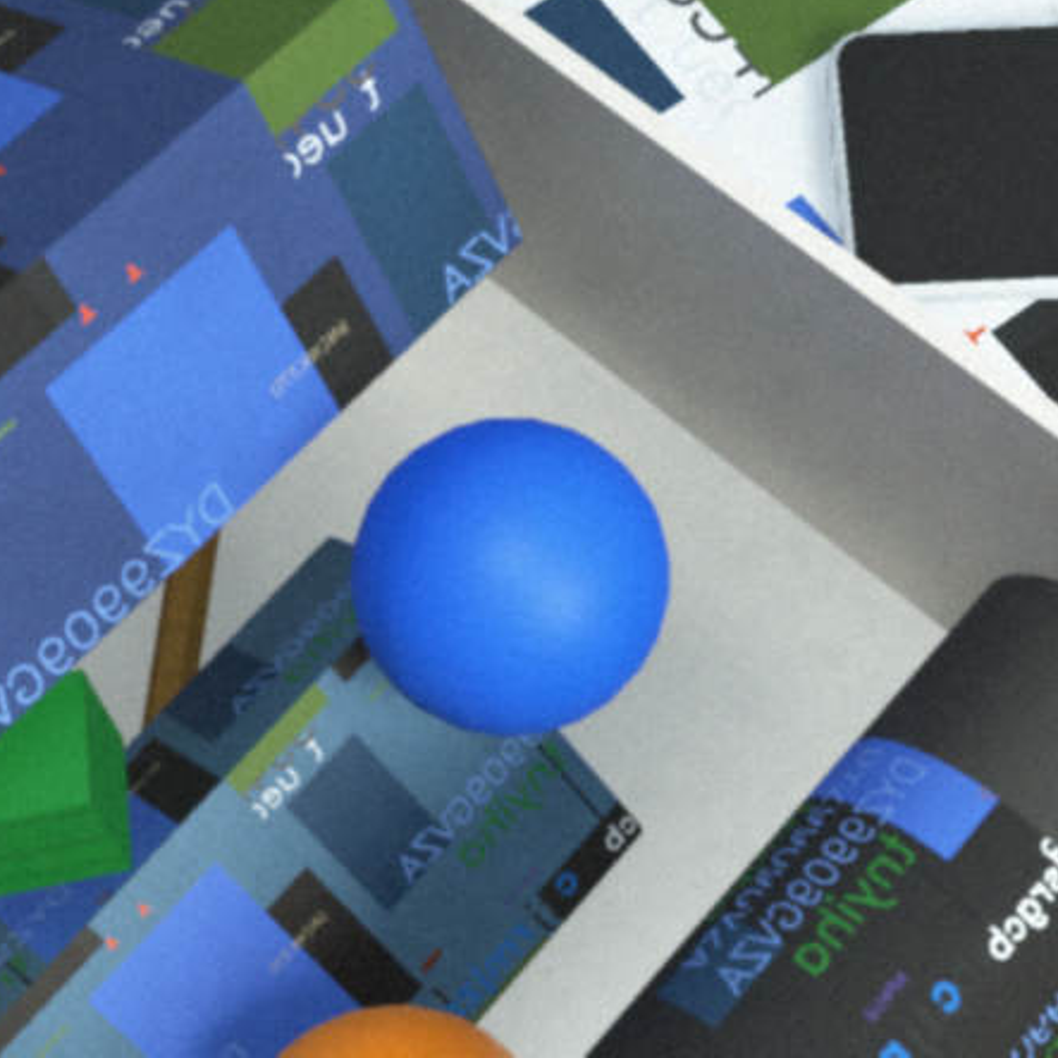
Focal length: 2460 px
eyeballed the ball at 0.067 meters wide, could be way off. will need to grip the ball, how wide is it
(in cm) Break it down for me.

Distance from the camera: about 42.5 cm
Opposite edges: (352, 577), (667, 577)
Size in the image = 667 - 352 = 315 px
Actual size = distance from the camera * size in the image / focal length = 42.5 * 315 / 2460 = 5.4 cm
